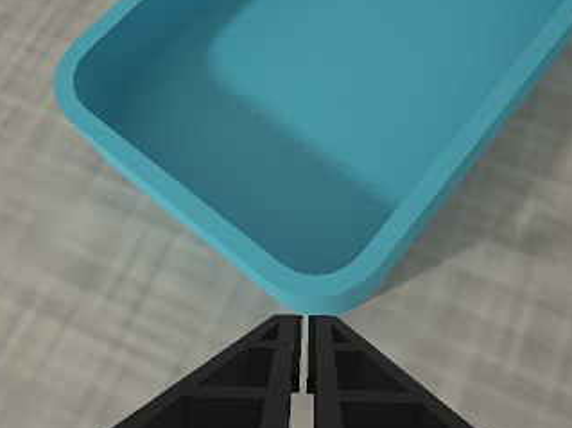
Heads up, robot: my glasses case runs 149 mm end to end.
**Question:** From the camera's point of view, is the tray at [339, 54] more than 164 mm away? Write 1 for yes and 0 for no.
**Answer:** 1

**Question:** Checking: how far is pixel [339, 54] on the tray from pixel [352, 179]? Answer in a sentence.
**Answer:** Pixel [339, 54] on the tray and pixel [352, 179] are 47 mm apart.

